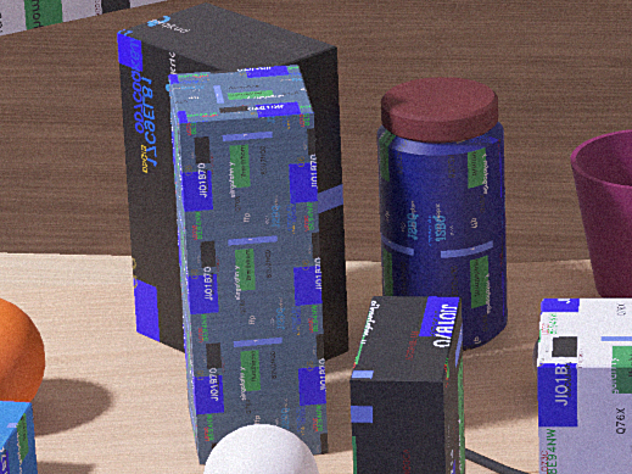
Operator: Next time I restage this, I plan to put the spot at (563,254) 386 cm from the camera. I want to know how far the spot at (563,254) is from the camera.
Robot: ~400 cm
